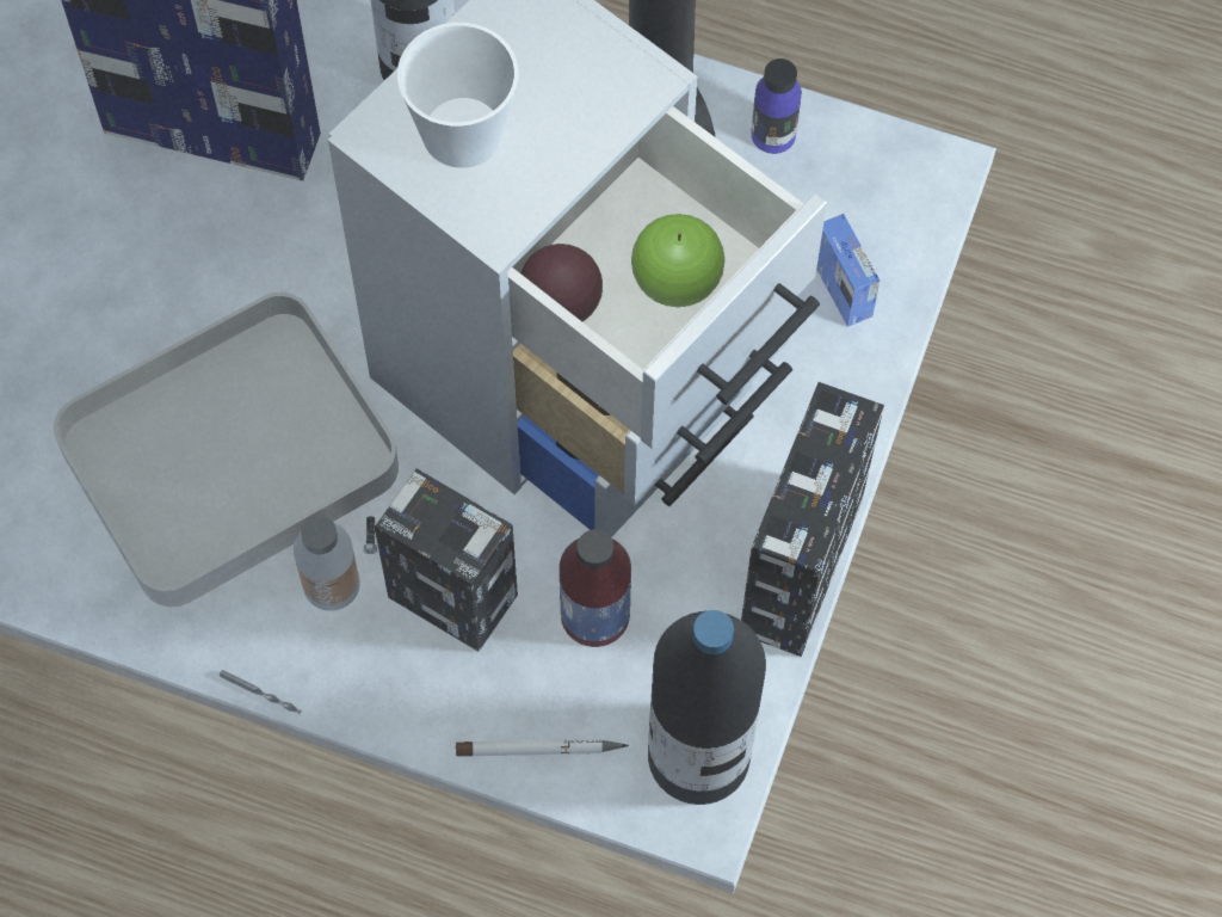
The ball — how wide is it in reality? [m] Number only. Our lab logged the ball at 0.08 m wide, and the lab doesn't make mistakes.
0.08
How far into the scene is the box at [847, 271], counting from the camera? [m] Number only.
3.18
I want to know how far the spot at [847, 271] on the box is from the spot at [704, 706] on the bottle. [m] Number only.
0.68
